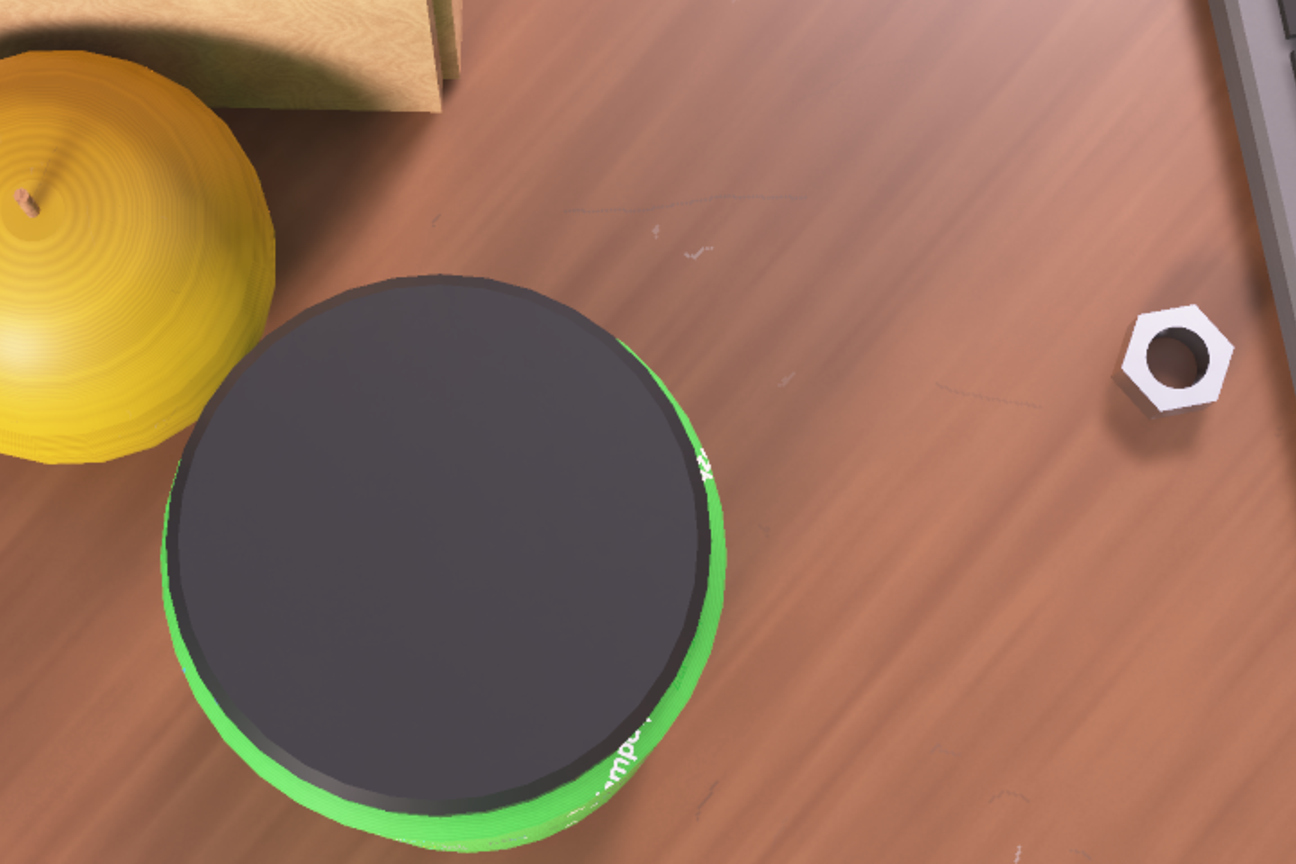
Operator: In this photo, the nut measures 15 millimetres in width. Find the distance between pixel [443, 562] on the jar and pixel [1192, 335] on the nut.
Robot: 149 millimetres
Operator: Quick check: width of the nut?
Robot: 15 millimetres
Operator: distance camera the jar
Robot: 262 millimetres
